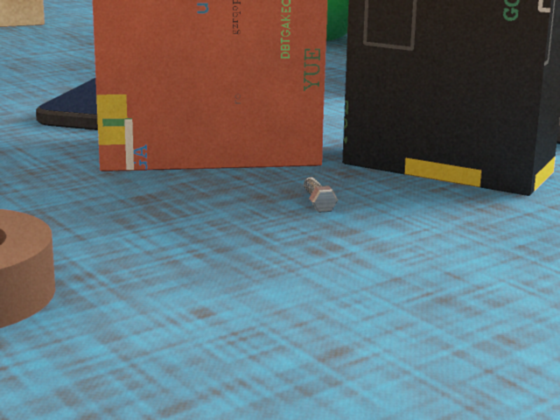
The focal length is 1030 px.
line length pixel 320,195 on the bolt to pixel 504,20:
103 mm
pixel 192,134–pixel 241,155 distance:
24 mm
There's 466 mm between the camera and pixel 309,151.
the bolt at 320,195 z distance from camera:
409 mm
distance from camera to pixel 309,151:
466 mm
